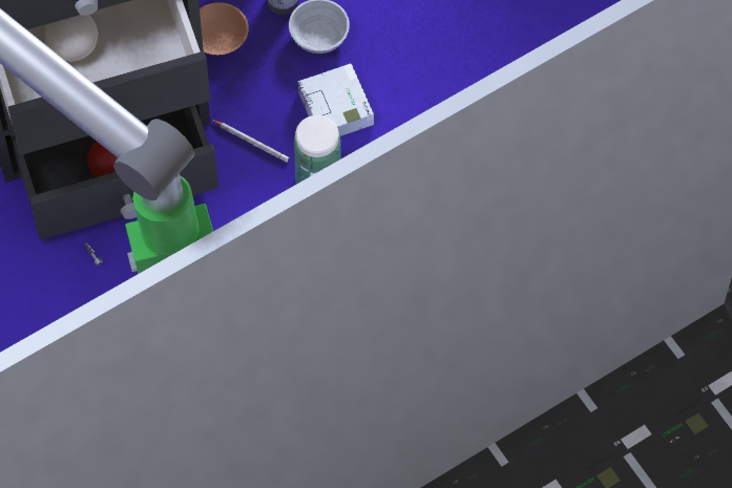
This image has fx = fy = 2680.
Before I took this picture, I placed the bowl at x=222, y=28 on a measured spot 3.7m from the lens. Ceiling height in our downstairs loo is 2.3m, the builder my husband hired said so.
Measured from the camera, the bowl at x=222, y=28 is 3.7m away.
